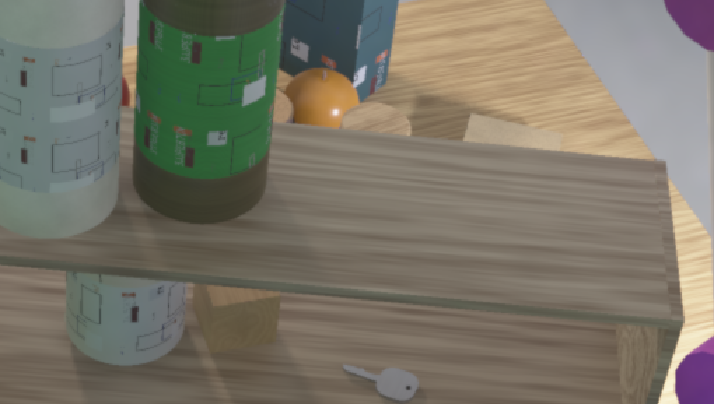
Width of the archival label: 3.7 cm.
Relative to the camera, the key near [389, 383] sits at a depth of 140.5 cm.
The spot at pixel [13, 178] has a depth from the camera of 124.3 cm.
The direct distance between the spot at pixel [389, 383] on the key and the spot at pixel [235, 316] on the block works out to 11.7 cm.
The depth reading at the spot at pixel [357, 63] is 203.1 cm.
